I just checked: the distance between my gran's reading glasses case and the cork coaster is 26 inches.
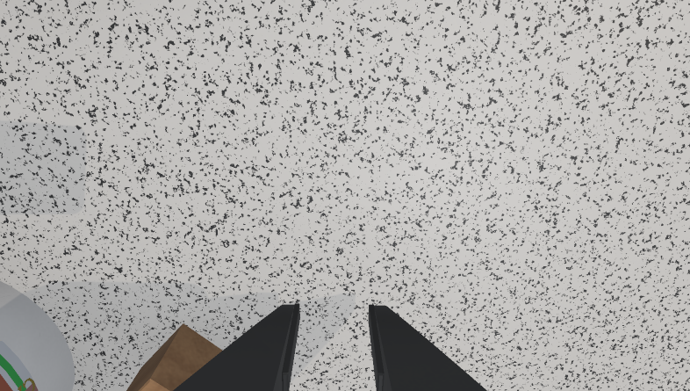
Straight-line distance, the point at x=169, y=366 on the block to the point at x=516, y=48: 5 inches.
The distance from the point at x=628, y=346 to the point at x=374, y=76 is 5 inches.
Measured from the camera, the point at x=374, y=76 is 4 inches away.
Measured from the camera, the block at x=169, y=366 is 4 inches away.
